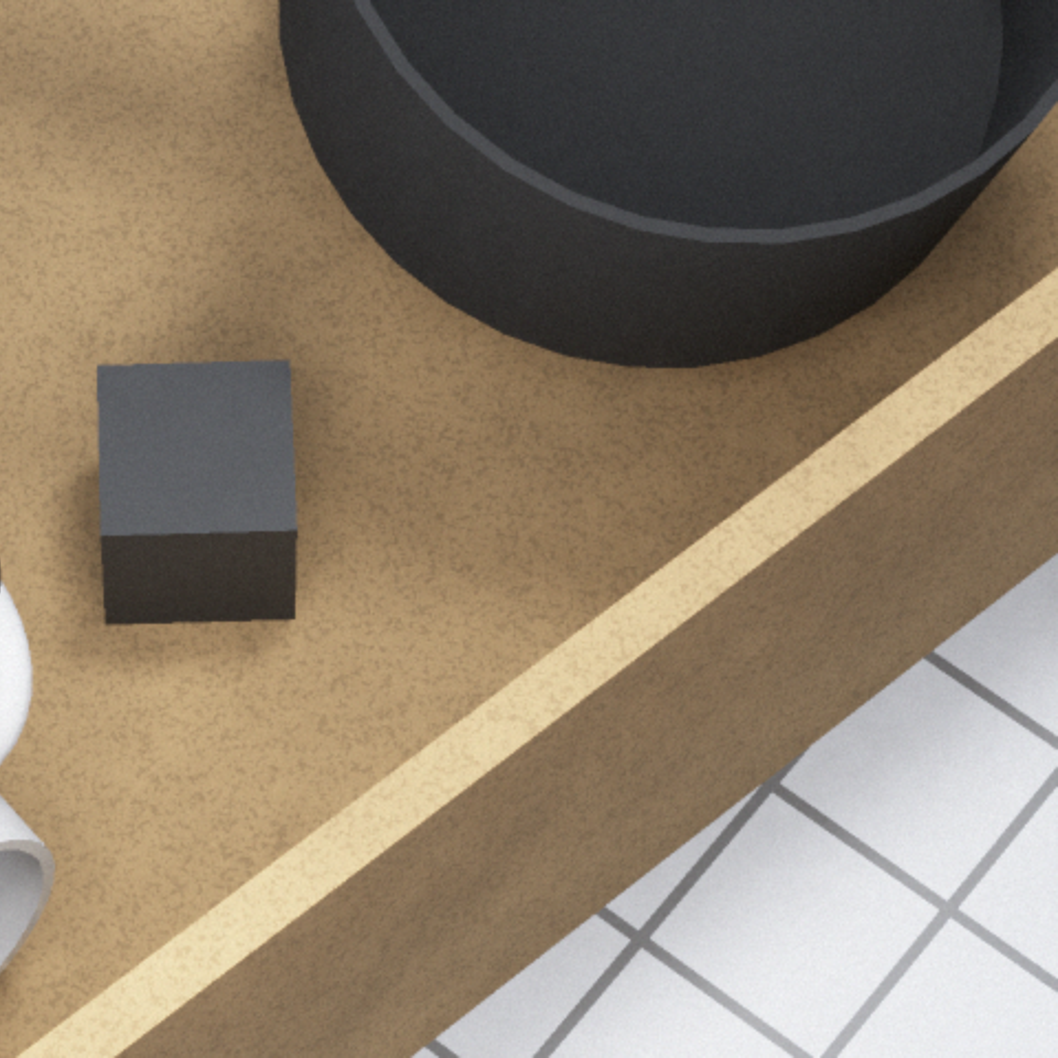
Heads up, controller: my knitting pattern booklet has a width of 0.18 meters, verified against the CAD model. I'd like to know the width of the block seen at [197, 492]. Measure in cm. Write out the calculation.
Depth ≈ 109.4 cm
Endpoints: (99, 495), (293, 489)
Apparent span = √((293 - 99)² + (495 - 489)²) = 194 px
Focal length ≈ 5170 px
Real span = depth × apparent span / focal length = 109.4 × 194 / 5170 = 4.1 cm
